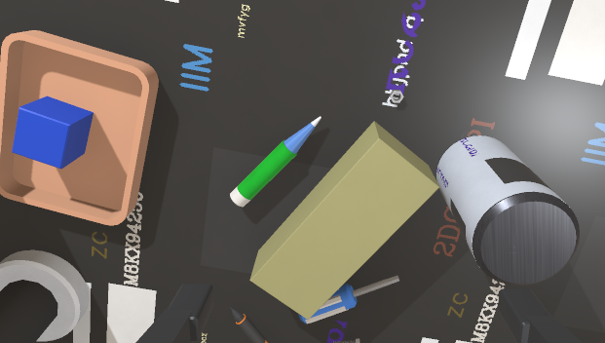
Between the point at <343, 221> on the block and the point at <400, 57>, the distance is 13.8 centimeters.
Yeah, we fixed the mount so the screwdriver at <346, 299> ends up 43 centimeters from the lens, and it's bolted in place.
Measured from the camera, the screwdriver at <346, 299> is 43 centimeters away.
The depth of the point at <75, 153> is 39.4 centimeters.
